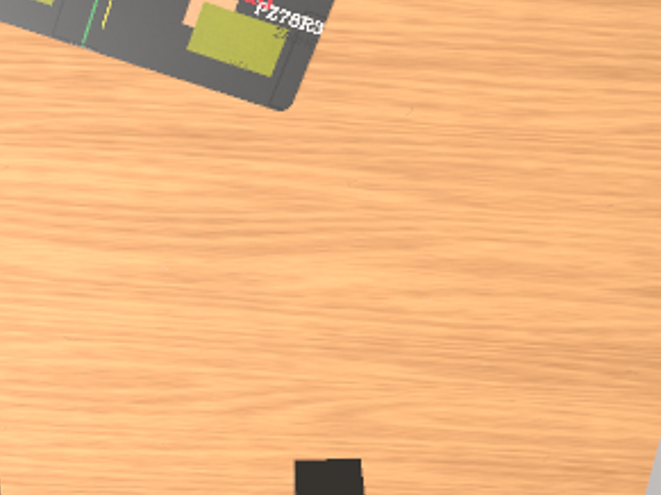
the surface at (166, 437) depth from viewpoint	368 millimetres.
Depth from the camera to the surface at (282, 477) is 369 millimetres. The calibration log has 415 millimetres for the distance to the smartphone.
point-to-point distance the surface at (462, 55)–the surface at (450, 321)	77 millimetres.
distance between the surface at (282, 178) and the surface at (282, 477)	97 millimetres.
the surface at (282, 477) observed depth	369 millimetres.
